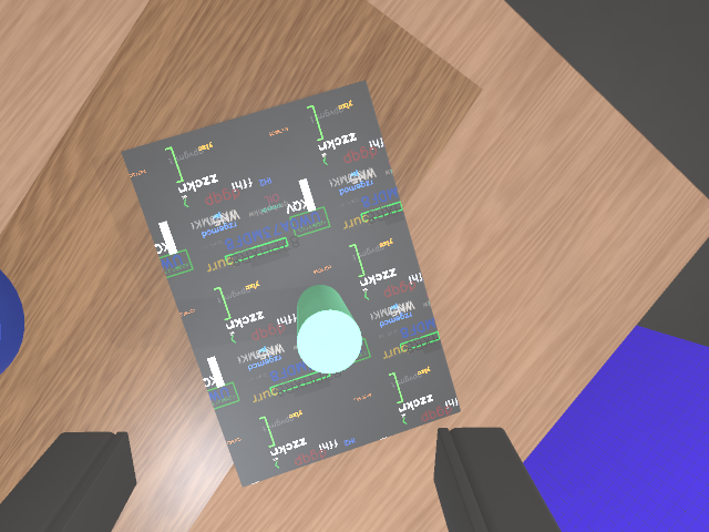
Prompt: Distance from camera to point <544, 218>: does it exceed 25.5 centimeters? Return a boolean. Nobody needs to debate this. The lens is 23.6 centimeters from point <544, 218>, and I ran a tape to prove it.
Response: False

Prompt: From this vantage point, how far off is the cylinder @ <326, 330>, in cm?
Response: 14.7

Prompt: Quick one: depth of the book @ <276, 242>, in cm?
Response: 20.2

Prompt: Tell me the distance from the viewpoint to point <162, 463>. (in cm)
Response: 22.1

